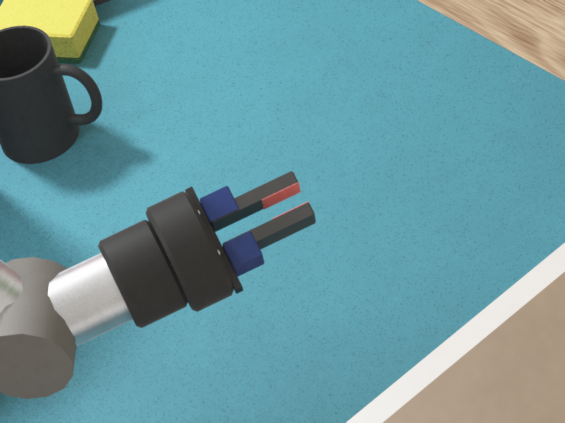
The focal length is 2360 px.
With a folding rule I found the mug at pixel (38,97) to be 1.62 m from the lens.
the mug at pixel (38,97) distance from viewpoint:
1.62 m.
